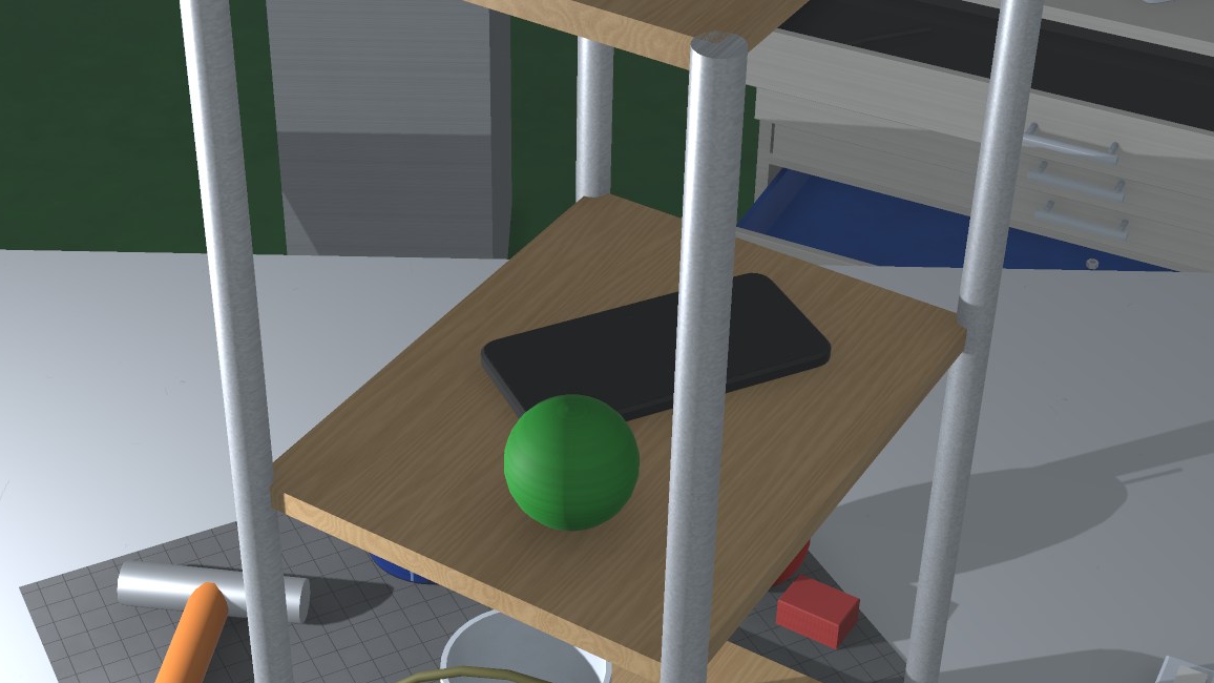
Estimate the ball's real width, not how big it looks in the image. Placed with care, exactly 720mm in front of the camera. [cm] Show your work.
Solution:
Depth ≈ 72.0 cm, as given
Opposite edges: (504, 462), (639, 462)
Size in the image = 639 - 504 = 135 px
Focal length ≈ 2140 px
Real size = depth × size in the image / focal length = 72.0 × 135 / 2140 = 4.5 cm
